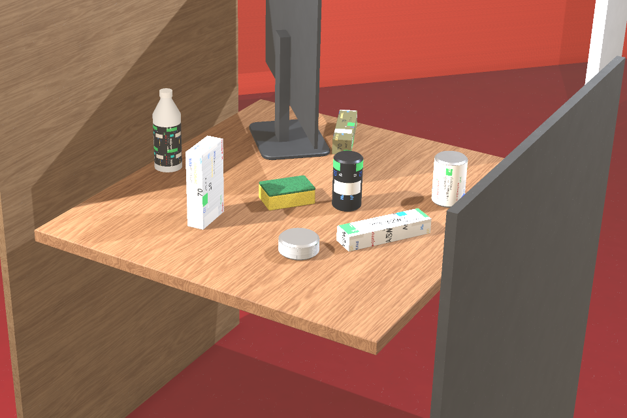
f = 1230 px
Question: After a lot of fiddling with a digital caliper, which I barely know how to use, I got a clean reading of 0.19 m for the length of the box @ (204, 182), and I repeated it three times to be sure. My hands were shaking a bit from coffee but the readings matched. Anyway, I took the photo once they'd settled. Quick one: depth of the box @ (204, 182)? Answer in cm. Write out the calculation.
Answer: Actual size: about 19.0 cm (given)
Endpoints: (204, 138), (205, 227)
Apparent size = sqrt((205 - 204)^2 + (227 - 138)^2) = 89 px
Distance = focal length * actual size / apparent size = 1230 * 19.0 / 89 = 262.6 cm
